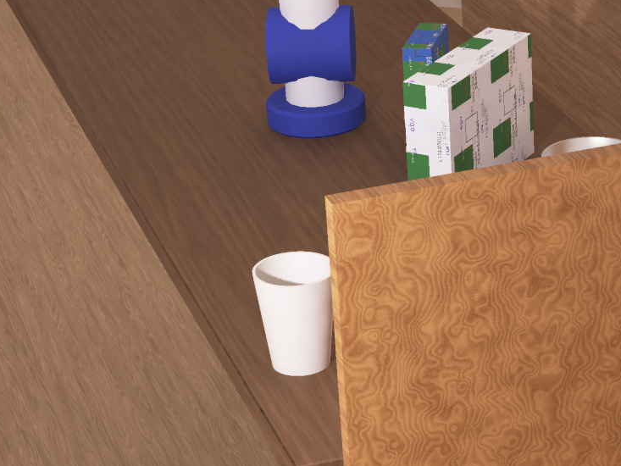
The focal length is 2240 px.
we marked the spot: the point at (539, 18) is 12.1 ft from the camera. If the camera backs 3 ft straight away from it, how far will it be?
That comes to 15.1 ft.
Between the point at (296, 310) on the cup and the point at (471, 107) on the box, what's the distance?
I get 1.6 ft.
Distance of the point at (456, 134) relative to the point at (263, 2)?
I get 3 ft.
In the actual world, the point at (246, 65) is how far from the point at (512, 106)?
1.9 ft
